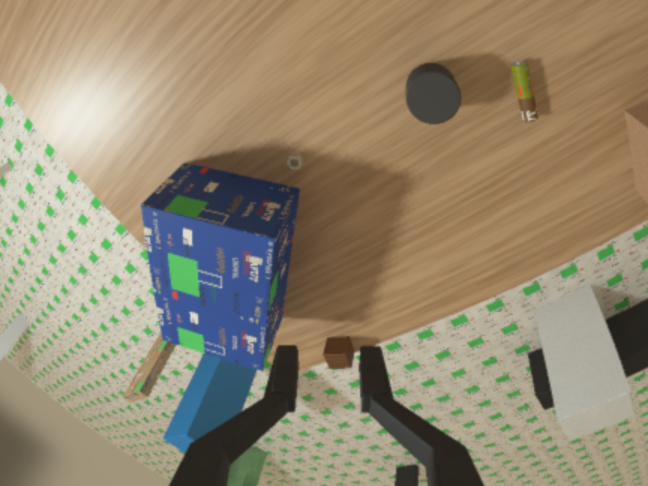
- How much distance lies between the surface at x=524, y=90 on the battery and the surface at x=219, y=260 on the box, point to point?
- 295 millimetres
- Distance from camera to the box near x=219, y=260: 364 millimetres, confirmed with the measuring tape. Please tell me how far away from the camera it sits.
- 364 millimetres
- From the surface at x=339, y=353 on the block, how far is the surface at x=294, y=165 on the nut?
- 245 millimetres
